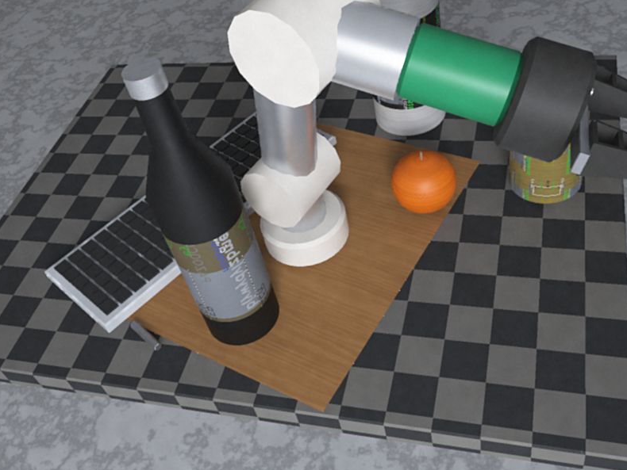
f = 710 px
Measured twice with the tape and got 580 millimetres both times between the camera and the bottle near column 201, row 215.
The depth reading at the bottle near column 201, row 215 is 580 millimetres.
